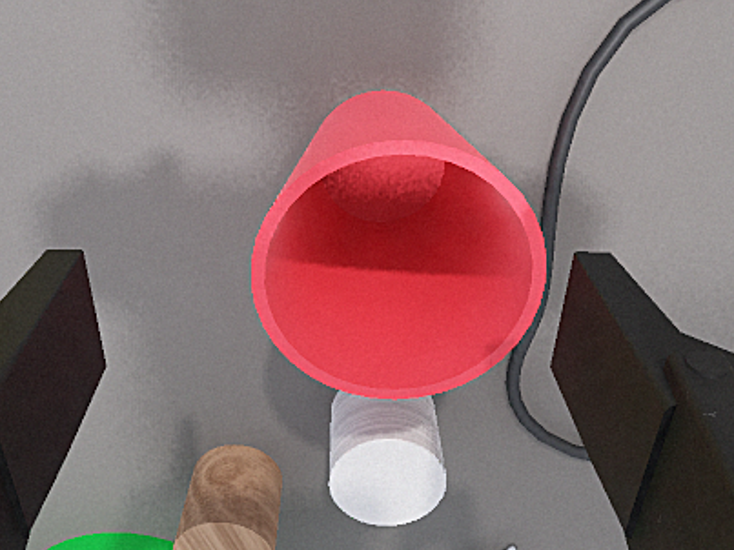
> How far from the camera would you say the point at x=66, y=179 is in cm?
about 22.5 cm
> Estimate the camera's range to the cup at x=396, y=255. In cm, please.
about 21.5 cm
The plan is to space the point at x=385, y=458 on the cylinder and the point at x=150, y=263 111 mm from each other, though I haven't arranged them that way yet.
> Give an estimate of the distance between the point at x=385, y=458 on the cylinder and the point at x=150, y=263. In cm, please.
about 10.5 cm
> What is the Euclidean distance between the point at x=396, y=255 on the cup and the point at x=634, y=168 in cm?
about 8.4 cm
